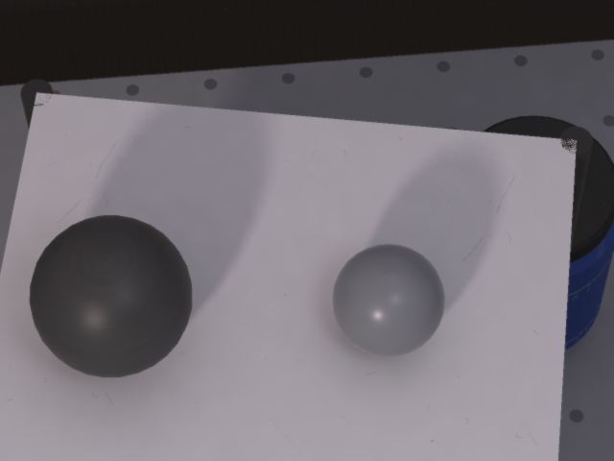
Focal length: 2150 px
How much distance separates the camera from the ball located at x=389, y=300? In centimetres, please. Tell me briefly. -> Estimated at 74 cm.
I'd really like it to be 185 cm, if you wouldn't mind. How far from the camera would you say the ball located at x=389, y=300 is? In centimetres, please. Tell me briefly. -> Roughly 74 cm from the viewpoint.
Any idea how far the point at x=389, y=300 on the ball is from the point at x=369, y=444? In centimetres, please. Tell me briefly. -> Roughly 5.3 cm.
